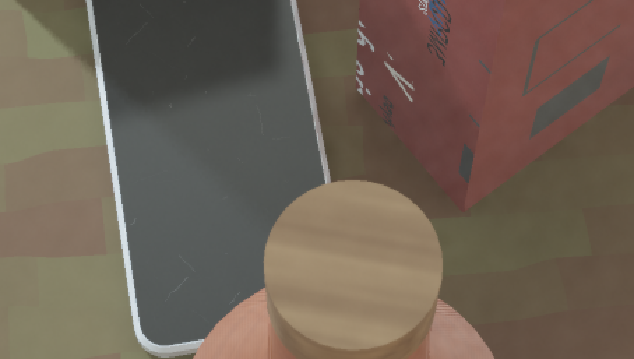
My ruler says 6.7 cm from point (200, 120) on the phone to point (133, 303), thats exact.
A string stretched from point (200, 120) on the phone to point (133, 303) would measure 6.7 cm.
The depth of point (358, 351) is 32 cm.
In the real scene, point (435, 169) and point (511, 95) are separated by 7.5 cm, point to point.
